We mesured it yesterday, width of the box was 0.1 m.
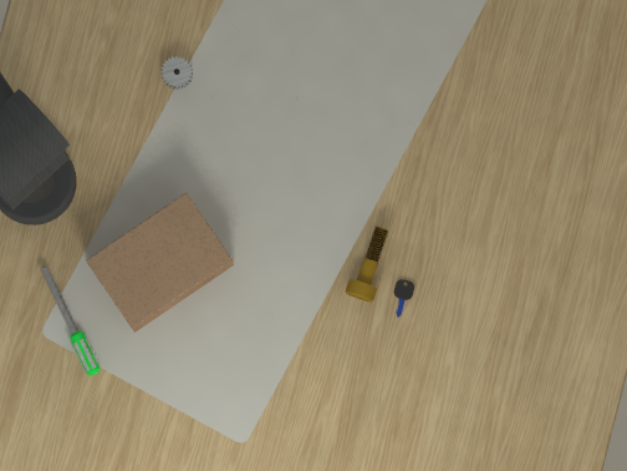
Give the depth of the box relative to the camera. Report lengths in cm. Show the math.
Actual size = 10.0 cm, as given
Opposite edges: (136, 227), (184, 298)
Size in the image = √((184 - 136)² + (298 - 227)²) = 86 px
Focal length ≈ 2740 px
Depth = focal length · actual size / size in the image = 2740 · 10.0 / 86 = 318.6 cm
